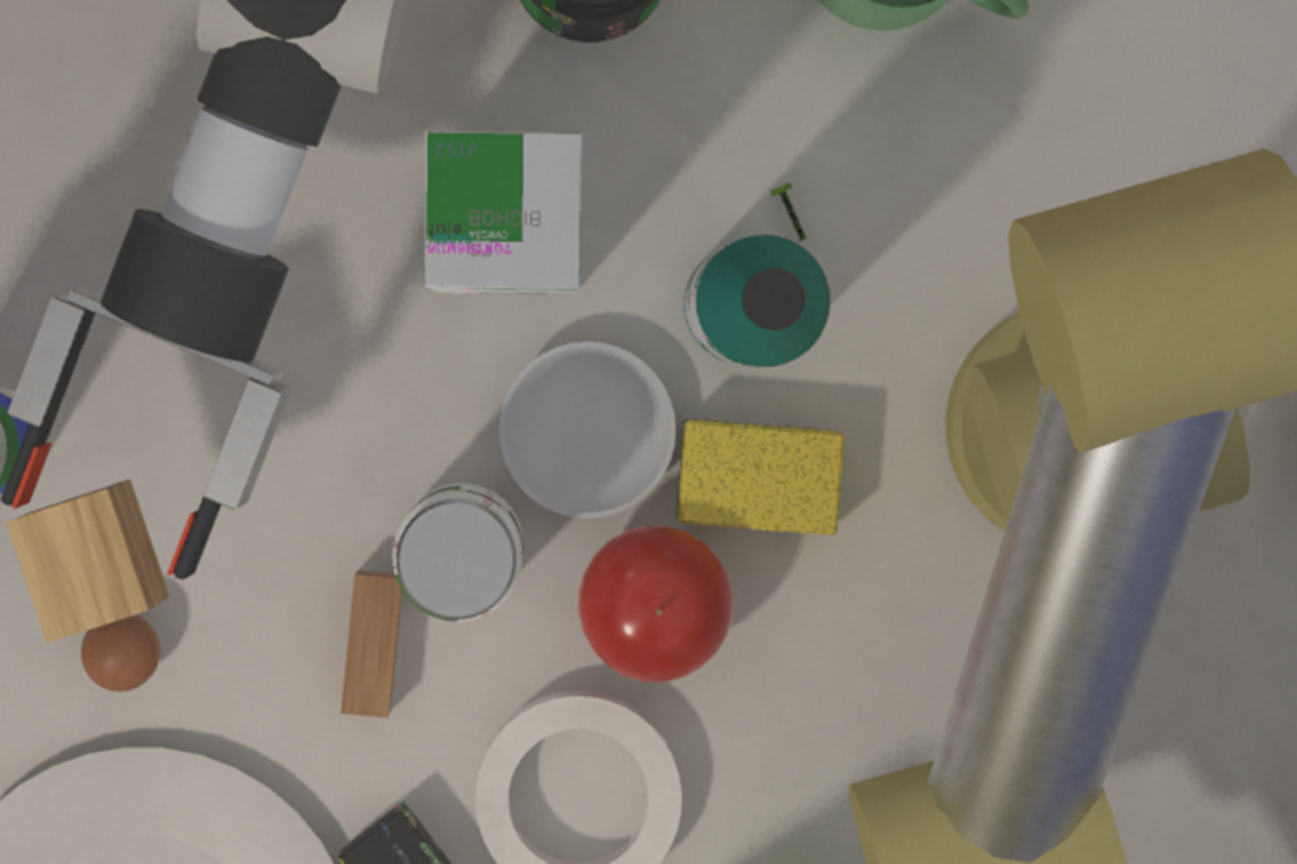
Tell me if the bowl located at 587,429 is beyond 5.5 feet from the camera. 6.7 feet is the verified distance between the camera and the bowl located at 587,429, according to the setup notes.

Yep

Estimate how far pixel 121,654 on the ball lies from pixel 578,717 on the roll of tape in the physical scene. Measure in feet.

About 1.1 feet

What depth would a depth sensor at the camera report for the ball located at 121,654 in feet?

About 6.5 feet

